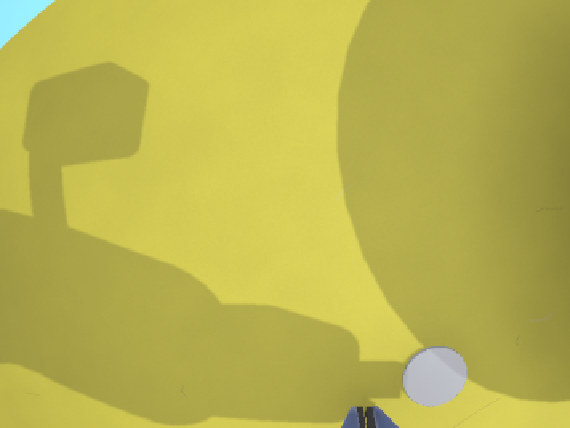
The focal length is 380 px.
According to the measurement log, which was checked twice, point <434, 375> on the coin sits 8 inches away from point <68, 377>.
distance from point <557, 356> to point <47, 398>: 12 inches
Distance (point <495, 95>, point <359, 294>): 4 inches
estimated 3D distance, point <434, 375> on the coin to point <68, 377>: 8 inches
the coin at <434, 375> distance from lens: 6 inches
